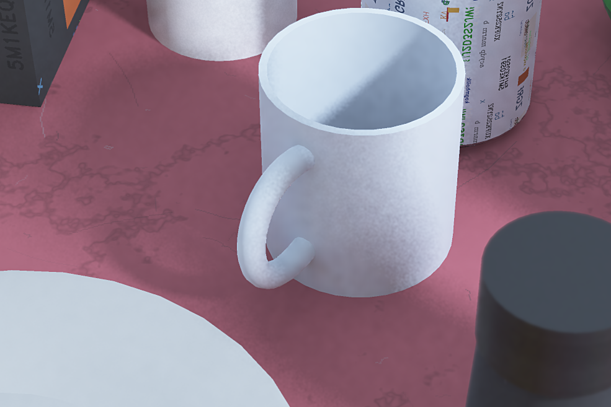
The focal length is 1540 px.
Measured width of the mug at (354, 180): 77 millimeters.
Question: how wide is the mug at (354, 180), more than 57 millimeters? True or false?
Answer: true

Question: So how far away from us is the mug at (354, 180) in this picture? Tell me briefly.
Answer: 578 millimeters from the camera.

